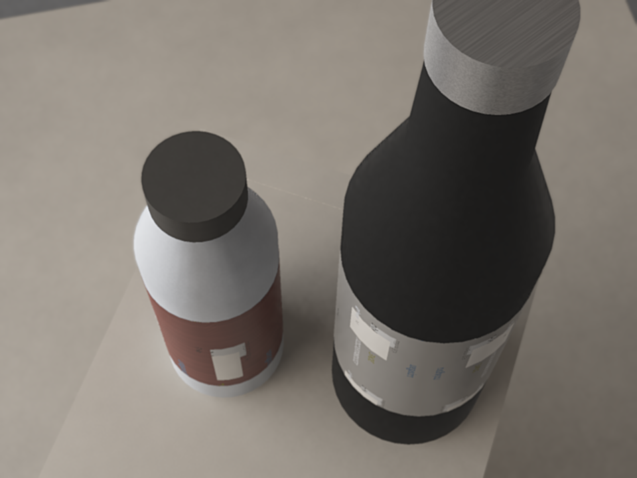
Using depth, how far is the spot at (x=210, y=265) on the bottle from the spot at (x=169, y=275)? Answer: 1.5 cm
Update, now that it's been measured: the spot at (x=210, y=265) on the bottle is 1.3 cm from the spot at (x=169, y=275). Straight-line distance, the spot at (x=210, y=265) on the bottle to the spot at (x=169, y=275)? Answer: 1.3 cm
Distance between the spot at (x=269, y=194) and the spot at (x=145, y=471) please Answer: 11.2 cm
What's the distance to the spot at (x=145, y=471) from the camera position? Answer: 34.9 cm
